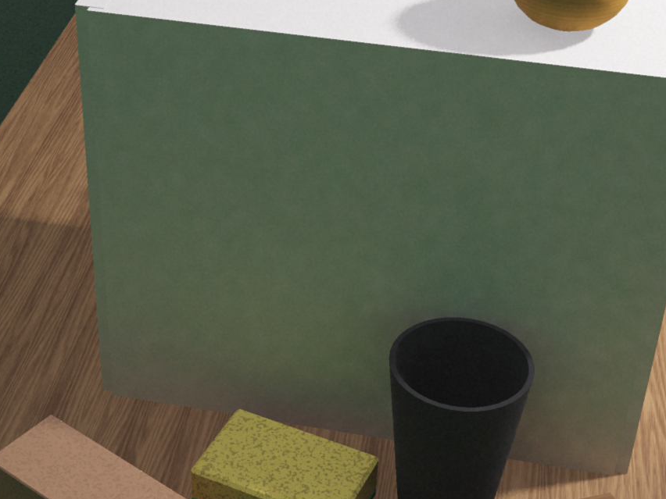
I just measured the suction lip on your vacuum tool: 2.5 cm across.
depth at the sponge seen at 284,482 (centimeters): 77
